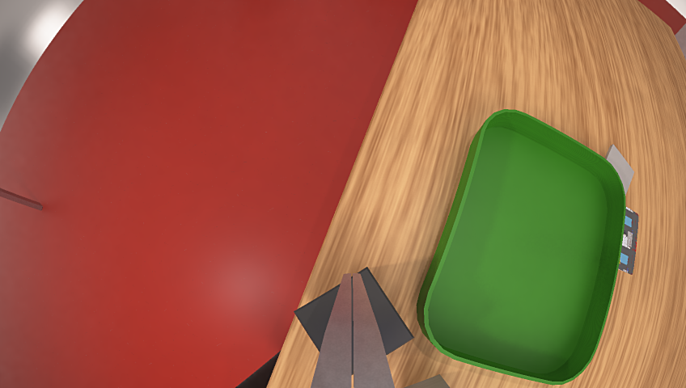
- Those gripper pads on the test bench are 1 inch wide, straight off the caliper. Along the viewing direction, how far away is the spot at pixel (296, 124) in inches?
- 46.1 inches
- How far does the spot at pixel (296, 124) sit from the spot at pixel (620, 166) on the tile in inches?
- 43.3 inches
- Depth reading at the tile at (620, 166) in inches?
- 10.3 inches
